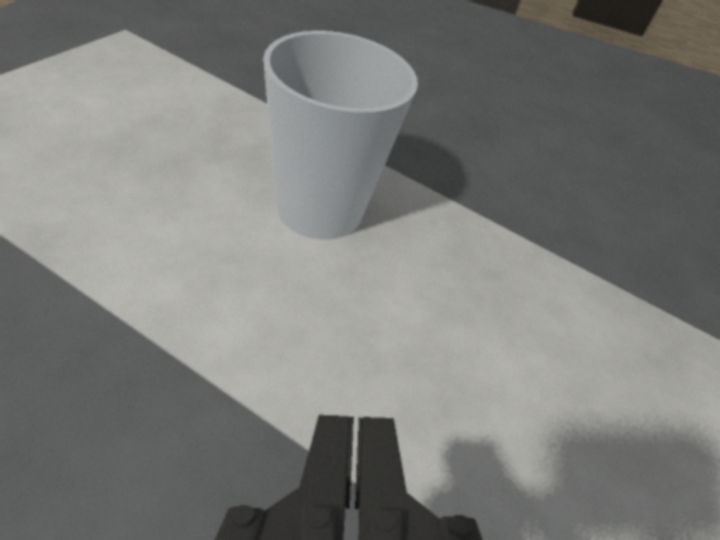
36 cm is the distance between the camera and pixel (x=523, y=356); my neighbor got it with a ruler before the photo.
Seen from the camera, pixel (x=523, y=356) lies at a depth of 36 cm.
